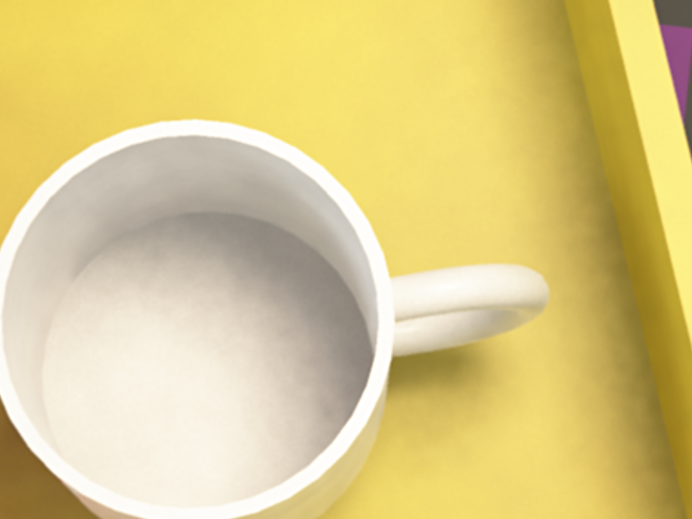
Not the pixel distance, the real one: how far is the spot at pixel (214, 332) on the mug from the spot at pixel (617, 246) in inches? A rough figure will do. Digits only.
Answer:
4
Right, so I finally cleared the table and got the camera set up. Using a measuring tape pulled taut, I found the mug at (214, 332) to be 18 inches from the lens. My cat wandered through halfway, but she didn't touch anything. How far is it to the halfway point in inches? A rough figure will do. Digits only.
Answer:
9
